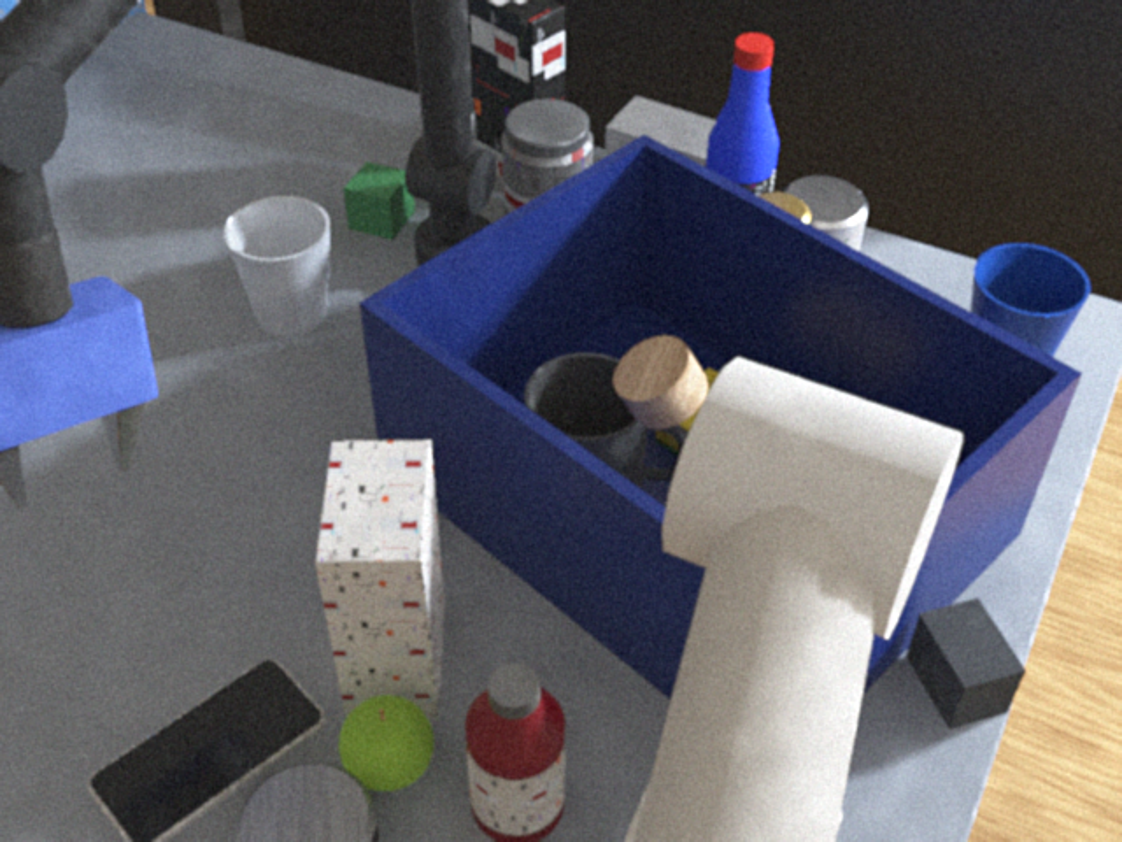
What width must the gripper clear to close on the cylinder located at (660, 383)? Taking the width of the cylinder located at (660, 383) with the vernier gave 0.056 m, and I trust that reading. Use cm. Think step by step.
True span ~ 5.6 cm (given)
There's nothing to calculate: the width is 5.6 cm.
